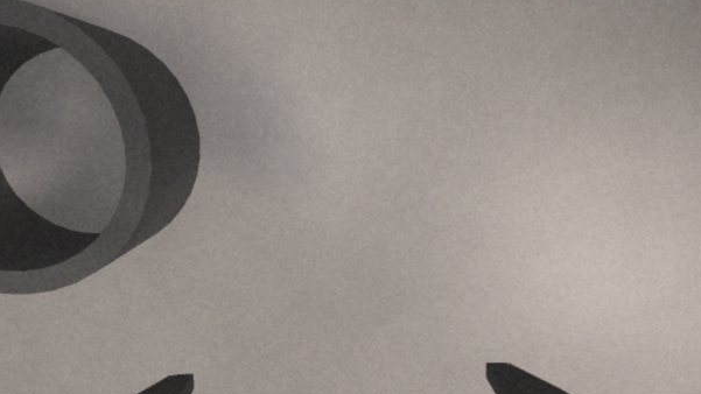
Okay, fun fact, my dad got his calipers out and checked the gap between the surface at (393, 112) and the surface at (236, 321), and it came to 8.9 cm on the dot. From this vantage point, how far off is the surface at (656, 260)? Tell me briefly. Depth: 15.8 cm.
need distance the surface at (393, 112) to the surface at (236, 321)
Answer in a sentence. I get 8.9 cm.
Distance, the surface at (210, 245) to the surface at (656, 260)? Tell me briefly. 15.1 cm
